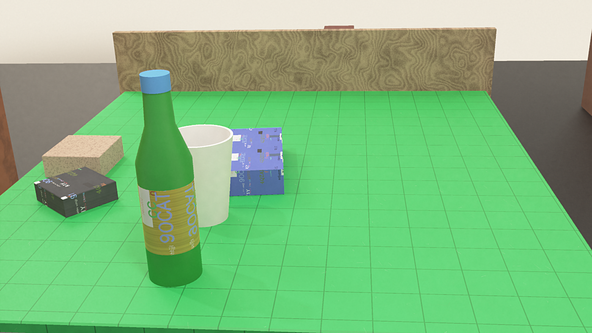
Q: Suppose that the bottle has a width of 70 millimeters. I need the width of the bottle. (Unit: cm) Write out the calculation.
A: Real size ~ 7.0 cm (given)
No estimate is needed, so the answer is 7.0 cm.
